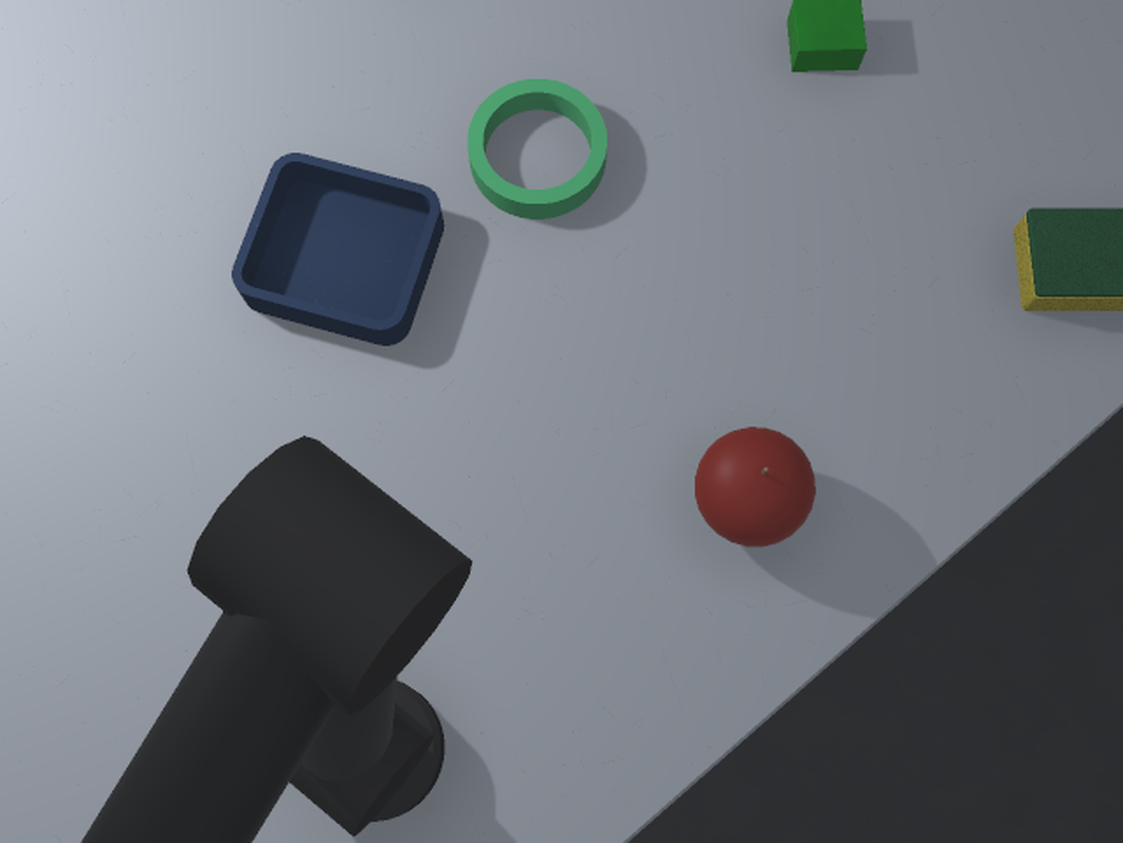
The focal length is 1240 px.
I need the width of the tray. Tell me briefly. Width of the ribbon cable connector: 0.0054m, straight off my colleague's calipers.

Close to 0.125m.

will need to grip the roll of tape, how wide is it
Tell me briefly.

Maybe 0.097m.

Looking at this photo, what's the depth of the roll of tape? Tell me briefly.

Around 0.89m.

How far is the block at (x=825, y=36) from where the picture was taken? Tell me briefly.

I'd estimate 0.887m.

